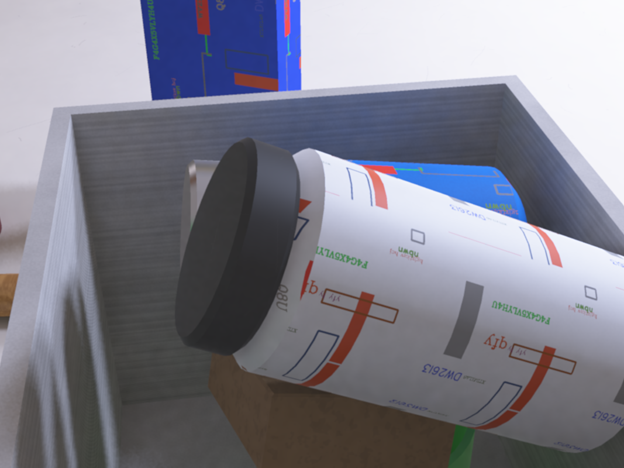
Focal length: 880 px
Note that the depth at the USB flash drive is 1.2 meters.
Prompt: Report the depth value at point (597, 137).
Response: 0.697 meters

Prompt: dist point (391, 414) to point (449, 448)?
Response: 0.027 meters

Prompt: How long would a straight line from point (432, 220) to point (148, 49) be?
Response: 0.357 meters

